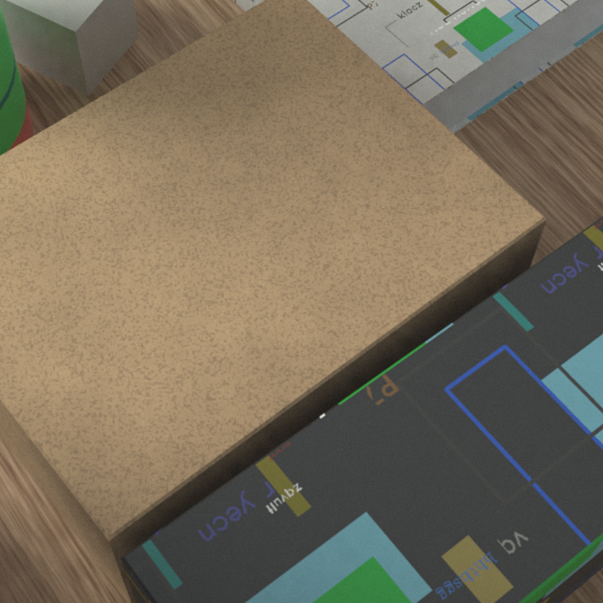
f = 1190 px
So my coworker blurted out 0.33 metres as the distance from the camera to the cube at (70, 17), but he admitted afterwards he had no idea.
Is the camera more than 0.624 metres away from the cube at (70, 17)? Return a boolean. false
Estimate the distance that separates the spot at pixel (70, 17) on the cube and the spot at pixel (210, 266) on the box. 0.139 metres
